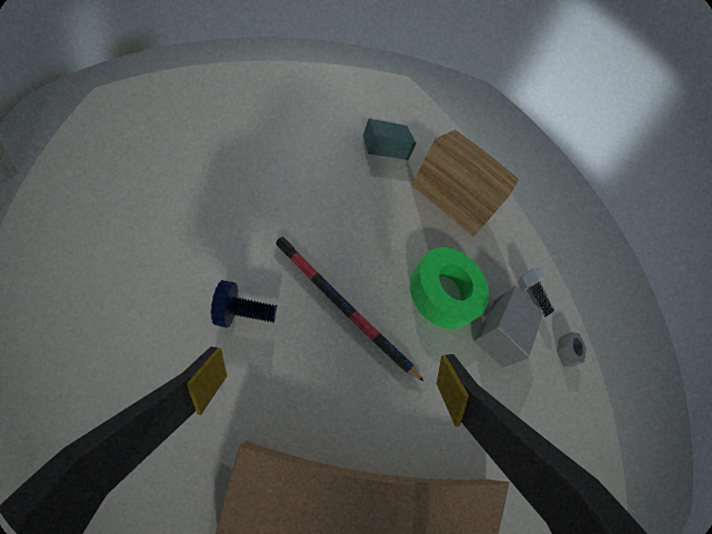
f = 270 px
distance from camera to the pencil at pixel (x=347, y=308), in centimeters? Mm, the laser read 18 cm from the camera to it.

18 cm

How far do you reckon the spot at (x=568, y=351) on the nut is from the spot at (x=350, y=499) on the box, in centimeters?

around 23.4 cm

